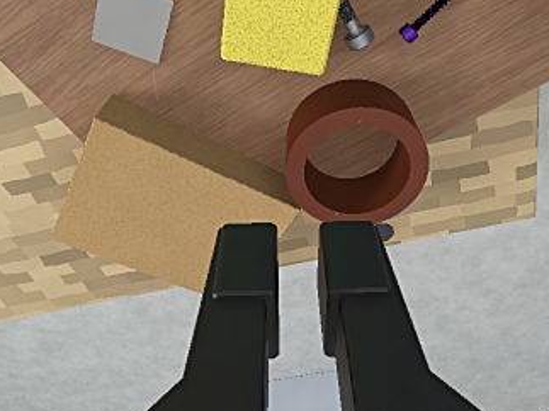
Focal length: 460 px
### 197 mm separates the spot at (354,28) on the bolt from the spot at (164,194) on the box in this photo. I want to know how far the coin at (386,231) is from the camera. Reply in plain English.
The camera is 457 mm from the coin at (386,231).

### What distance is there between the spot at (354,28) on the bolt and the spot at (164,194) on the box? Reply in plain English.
197 mm

